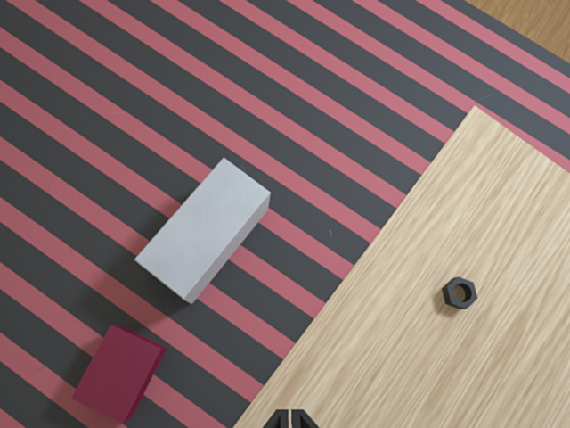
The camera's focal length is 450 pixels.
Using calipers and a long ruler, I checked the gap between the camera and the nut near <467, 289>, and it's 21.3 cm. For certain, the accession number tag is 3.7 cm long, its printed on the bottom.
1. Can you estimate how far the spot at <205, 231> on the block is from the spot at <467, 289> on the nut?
12.4 cm
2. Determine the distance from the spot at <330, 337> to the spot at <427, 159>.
10.3 cm
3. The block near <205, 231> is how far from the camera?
18.6 cm
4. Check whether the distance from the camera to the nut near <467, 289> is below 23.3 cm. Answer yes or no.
yes
